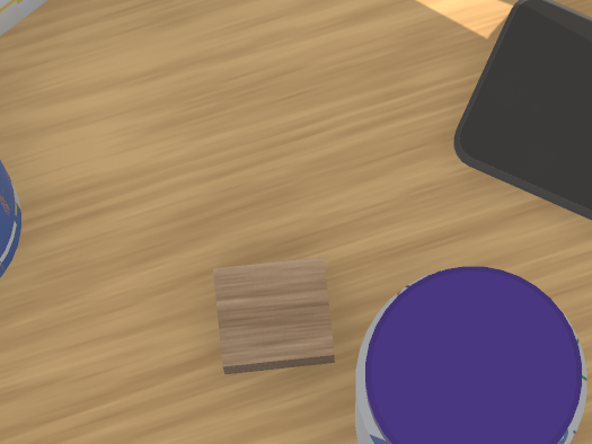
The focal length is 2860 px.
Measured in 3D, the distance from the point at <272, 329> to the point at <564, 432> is 14.7 cm.
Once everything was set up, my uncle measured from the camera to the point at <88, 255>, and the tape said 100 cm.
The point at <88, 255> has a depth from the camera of 100 cm.
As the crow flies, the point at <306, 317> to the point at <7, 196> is 11 cm.
